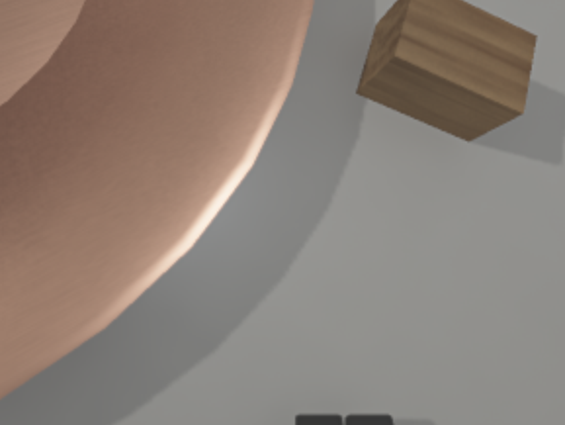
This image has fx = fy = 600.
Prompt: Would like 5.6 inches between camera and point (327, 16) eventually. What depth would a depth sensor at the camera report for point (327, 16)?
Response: ~6.4 inches

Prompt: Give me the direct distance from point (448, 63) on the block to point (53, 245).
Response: ~3.8 inches

